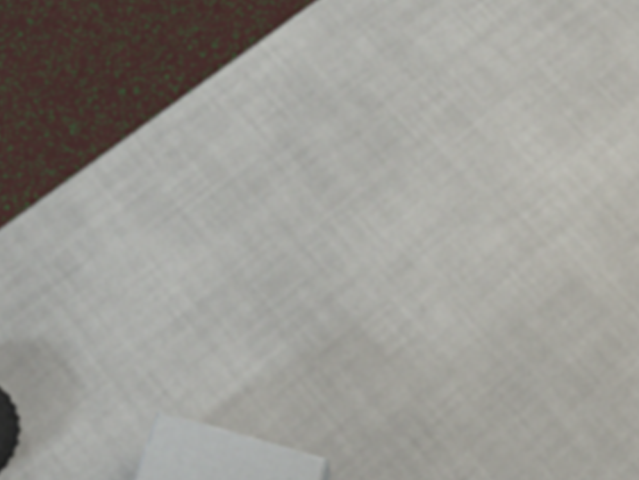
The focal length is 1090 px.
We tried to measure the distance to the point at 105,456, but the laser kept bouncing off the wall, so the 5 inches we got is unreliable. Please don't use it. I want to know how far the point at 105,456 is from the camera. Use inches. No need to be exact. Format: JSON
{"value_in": 15}

